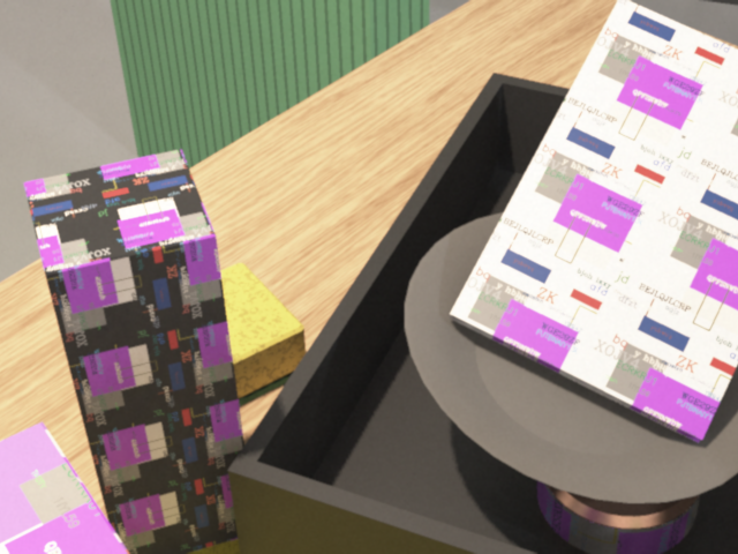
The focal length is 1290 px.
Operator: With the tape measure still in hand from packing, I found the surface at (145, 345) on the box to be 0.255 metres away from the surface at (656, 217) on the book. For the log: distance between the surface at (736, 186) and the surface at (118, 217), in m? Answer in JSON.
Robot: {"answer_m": 0.3}
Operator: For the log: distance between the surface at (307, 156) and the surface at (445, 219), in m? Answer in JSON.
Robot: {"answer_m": 0.14}
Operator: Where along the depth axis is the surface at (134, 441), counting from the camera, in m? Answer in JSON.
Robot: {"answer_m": 0.547}
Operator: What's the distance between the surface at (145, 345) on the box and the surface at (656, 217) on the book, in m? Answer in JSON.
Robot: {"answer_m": 0.255}
